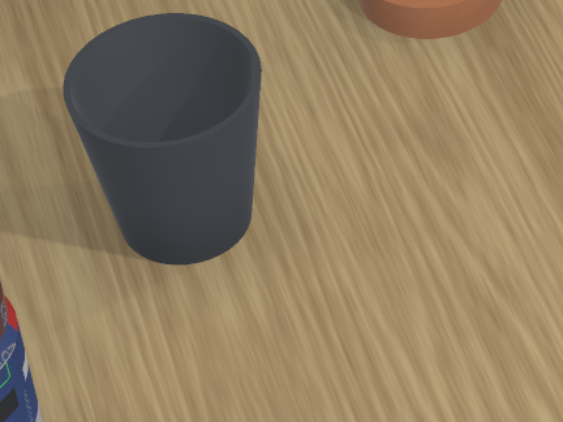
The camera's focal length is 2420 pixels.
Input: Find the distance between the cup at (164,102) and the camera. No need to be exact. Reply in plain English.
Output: Its depth is about 105 centimetres.
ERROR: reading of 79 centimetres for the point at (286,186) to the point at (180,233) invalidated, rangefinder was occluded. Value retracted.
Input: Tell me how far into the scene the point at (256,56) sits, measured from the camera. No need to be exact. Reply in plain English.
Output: 100 centimetres or so.
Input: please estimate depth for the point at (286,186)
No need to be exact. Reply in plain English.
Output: Somewhere near 107 centimetres.
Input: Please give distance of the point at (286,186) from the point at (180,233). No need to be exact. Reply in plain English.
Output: Close to 7 centimetres.
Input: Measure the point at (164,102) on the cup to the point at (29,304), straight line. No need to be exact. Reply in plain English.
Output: The distance is about 11 centimetres.
